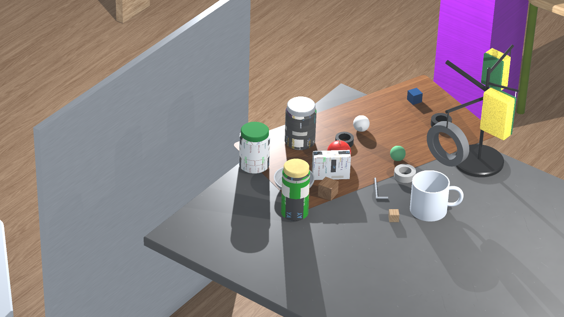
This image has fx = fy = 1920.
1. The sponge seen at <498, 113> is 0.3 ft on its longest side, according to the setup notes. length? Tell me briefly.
The true length of the sponge seen at <498, 113>, not its pixel size, is 0.3 ft.
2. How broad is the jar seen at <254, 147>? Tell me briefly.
The physical width of the jar seen at <254, 147> comes out to 0.2 ft.
